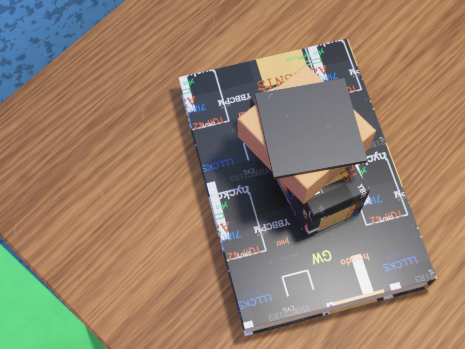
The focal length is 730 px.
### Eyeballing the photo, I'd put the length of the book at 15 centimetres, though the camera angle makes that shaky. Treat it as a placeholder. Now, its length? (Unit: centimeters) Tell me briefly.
I make the book about 19.6 centimetres.

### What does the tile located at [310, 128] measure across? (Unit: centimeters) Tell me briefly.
My estimate is 5.7 centimetres.

